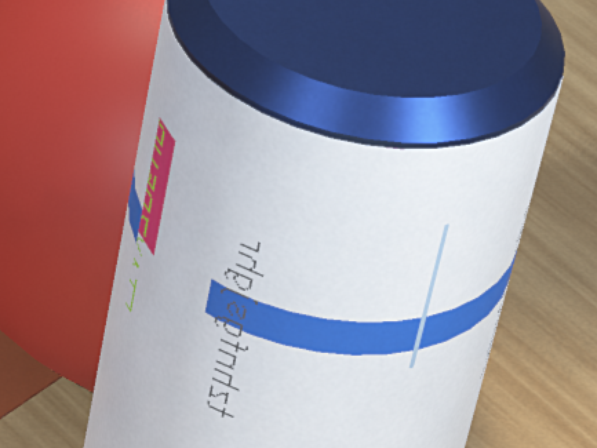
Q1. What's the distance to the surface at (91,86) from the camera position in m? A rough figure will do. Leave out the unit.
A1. 0.54

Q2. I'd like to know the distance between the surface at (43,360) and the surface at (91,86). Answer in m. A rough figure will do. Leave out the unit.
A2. 0.05

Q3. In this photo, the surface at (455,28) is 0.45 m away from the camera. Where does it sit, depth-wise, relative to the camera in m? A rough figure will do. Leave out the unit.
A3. 0.45

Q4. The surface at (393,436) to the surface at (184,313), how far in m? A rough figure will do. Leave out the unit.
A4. 0.03

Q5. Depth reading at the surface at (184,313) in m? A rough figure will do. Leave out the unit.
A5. 0.46

